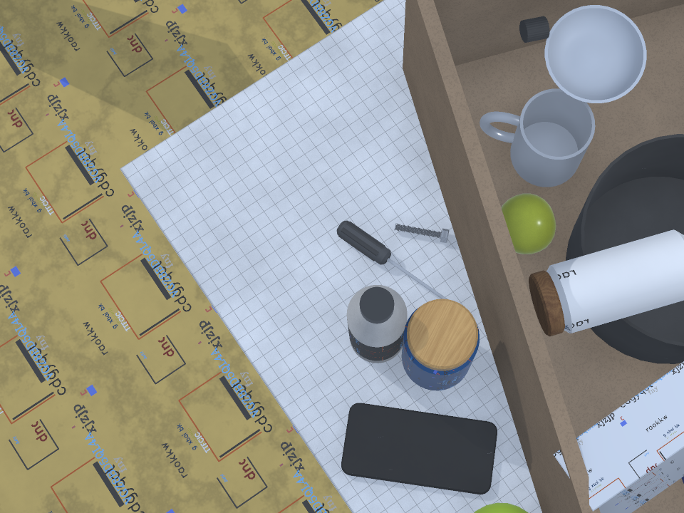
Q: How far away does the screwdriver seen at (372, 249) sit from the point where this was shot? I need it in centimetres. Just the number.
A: 121.2
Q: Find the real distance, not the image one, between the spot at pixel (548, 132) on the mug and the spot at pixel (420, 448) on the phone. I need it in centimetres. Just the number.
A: 34.6
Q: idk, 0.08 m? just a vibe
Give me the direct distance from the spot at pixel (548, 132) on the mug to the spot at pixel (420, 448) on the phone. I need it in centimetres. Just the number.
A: 34.6
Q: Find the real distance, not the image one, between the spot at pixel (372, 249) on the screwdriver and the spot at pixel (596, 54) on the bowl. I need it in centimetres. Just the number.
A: 28.7
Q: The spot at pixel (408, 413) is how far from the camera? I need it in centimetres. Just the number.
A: 118.2
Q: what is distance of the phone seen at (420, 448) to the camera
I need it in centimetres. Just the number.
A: 117.4
